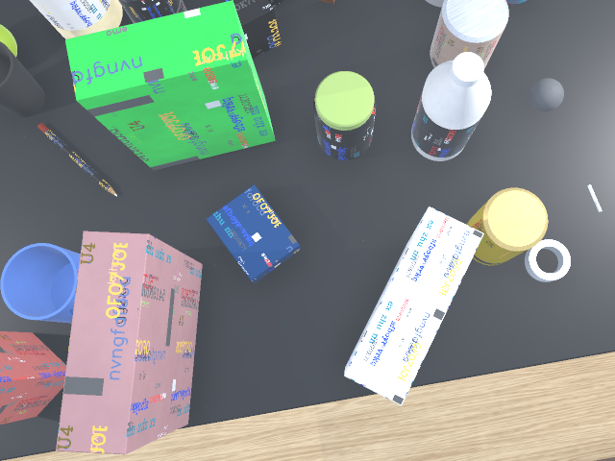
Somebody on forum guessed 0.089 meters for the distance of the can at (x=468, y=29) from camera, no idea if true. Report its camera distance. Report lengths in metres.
It's about 0.673 meters away.

